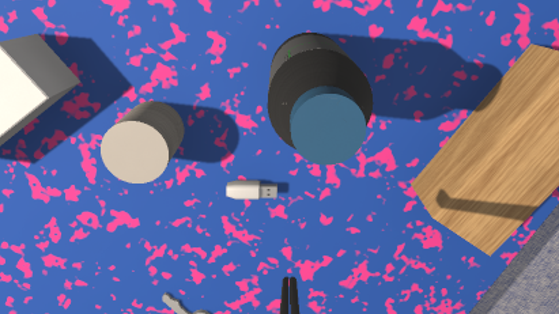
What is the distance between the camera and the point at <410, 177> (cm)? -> 31.6 centimeters
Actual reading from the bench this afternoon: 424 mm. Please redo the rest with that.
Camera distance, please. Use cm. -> 42.4 centimeters
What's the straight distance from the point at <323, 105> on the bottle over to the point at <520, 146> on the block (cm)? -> 20.2 centimeters
